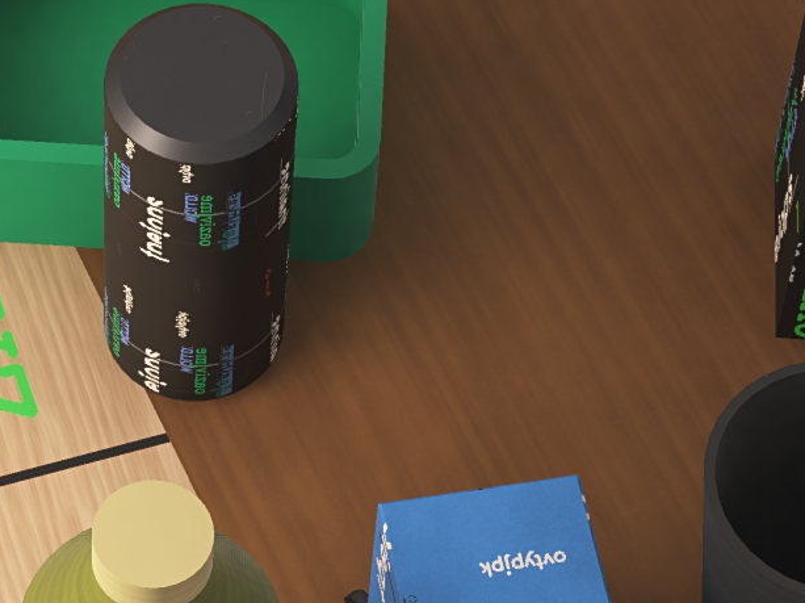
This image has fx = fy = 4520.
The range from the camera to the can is 123 cm.
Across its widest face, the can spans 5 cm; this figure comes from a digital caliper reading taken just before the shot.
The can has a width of 5 cm.
